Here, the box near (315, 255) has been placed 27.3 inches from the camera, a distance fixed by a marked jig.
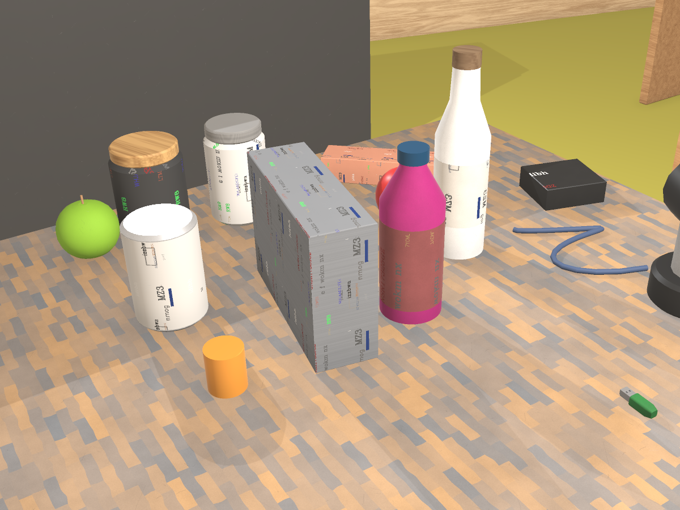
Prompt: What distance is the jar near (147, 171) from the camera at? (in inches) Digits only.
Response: 36.2

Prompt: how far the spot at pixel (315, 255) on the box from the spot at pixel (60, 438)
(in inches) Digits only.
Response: 10.4

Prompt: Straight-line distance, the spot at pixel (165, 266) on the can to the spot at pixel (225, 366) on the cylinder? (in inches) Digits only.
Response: 5

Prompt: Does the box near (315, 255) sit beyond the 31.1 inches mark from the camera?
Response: nope

